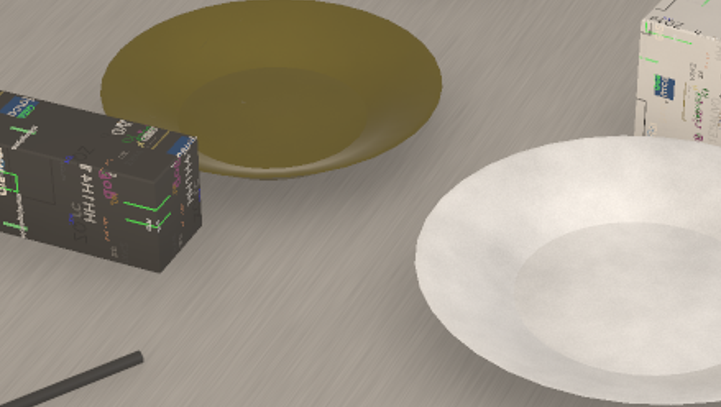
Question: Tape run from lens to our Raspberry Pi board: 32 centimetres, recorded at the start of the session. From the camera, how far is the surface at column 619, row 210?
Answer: 104.6 centimetres

